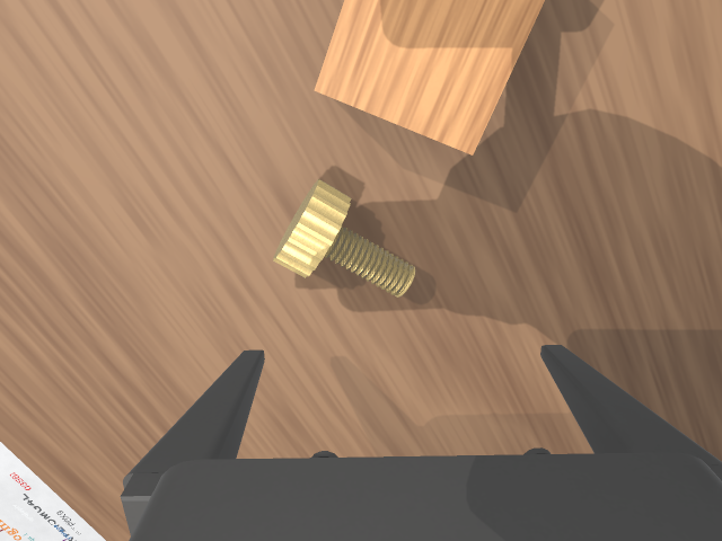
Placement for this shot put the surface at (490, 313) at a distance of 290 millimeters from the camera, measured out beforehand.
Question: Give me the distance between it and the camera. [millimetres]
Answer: You said it's 290 millimeters.

